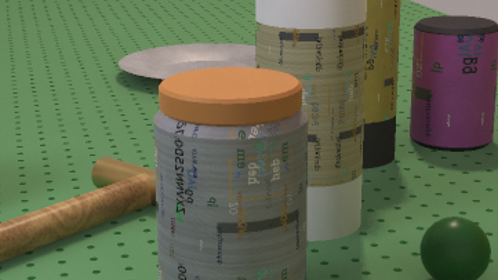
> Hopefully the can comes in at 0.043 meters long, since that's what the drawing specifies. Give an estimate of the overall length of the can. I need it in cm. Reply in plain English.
Approximately 11.9 cm.
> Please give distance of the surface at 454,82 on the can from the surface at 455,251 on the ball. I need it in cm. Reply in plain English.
The distance is about 29.7 cm.
